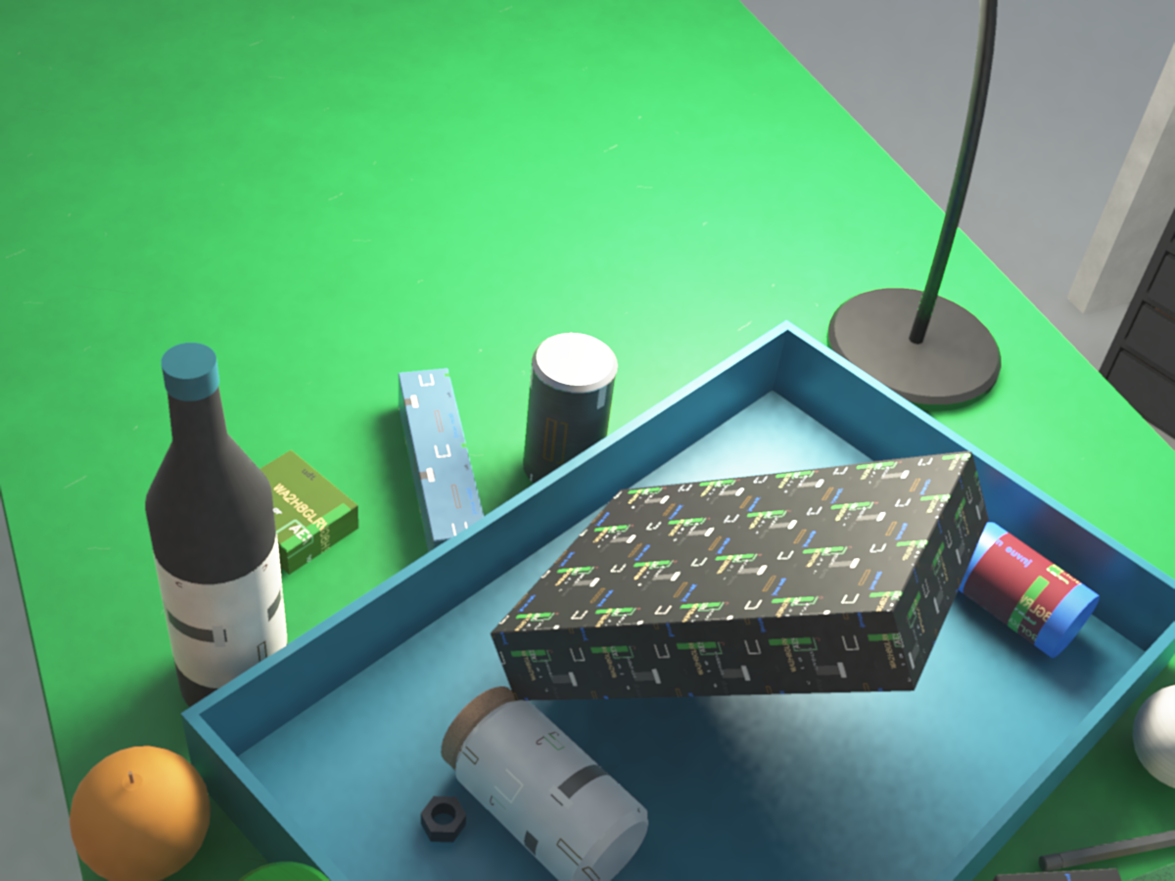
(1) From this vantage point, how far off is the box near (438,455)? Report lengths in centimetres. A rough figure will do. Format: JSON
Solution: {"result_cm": 112}
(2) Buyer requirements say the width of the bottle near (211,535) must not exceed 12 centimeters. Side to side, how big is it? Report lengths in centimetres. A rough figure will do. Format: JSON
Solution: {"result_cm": 7}
